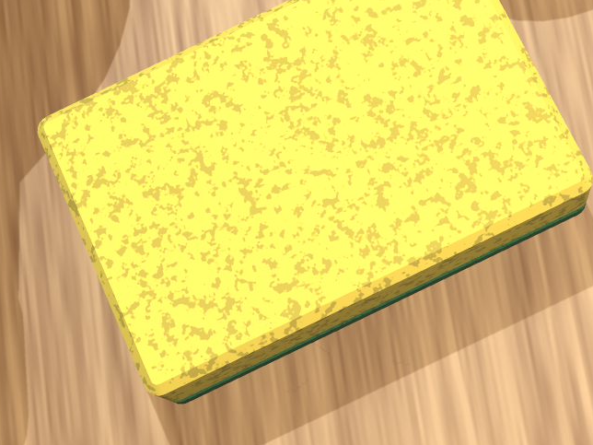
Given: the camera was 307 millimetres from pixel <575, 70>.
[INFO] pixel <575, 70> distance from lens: 307 millimetres
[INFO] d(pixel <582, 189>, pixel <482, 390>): 49 millimetres
